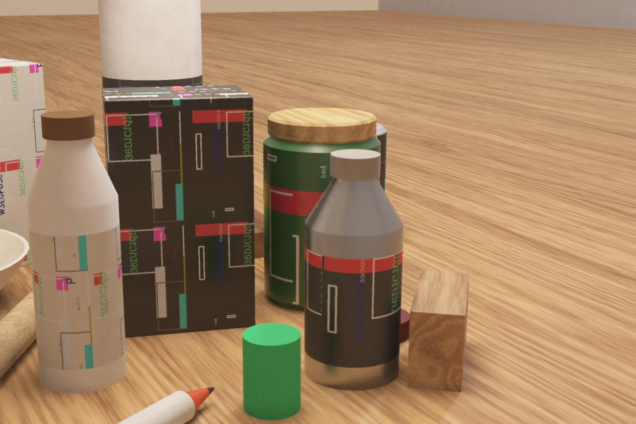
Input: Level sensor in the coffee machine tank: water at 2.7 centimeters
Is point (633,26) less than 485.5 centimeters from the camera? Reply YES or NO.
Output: YES
